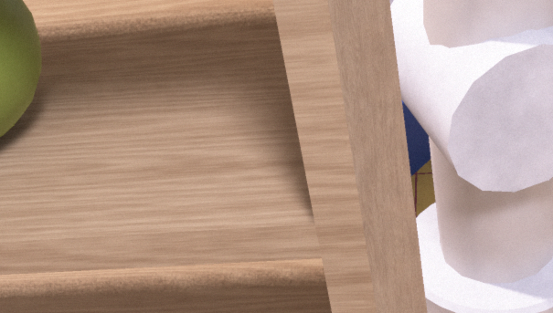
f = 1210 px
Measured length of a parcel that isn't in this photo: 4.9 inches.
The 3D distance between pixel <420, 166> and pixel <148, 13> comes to 18.7 inches.
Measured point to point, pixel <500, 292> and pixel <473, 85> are 7.4 inches apart.
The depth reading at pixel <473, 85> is 27.3 inches.
